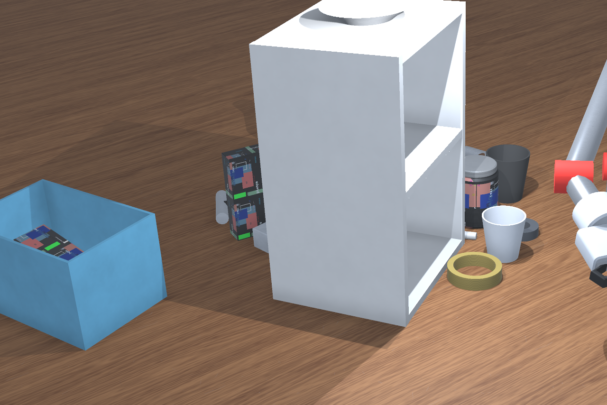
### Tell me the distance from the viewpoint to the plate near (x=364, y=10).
1.69 m

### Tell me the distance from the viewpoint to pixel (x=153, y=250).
1.76 m

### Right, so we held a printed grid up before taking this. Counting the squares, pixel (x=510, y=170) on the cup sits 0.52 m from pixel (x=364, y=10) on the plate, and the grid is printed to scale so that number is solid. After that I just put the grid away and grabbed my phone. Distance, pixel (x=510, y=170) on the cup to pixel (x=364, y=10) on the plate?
0.52 m

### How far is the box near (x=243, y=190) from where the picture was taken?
1.95 m

